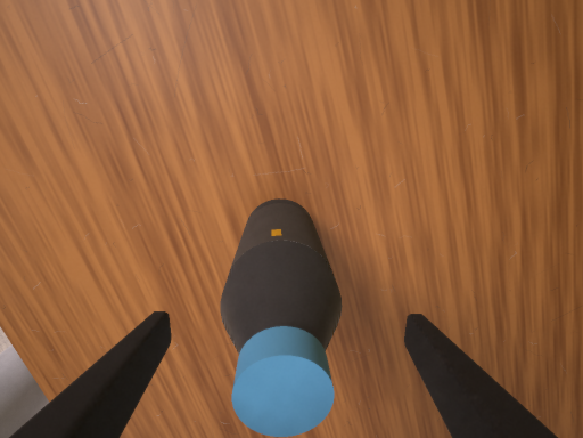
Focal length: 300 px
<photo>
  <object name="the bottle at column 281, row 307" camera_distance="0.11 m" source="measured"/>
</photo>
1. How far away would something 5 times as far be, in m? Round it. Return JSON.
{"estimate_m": 0.55}
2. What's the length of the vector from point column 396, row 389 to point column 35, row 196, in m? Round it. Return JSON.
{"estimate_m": 0.35}
